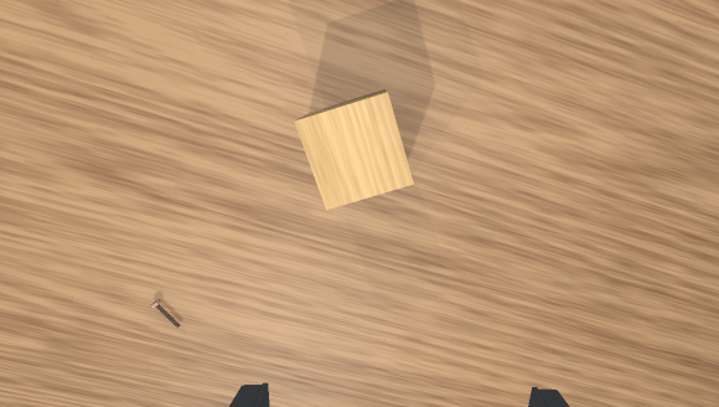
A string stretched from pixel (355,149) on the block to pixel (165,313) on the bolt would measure 18.1 cm.
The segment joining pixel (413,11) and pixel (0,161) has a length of 25.9 cm.
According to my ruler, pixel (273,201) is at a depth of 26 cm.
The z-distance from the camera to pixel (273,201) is 26 cm.
